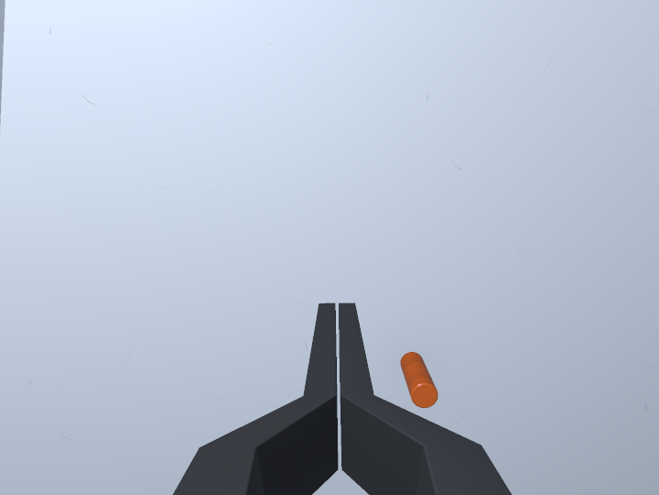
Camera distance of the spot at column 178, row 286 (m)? Looks like 0.29 metres.
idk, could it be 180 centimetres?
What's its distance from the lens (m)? Approximately 0.29 metres.
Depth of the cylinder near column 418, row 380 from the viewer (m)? Its depth is about 0.25 metres.
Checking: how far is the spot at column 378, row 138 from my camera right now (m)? The depth is 0.269 metres.
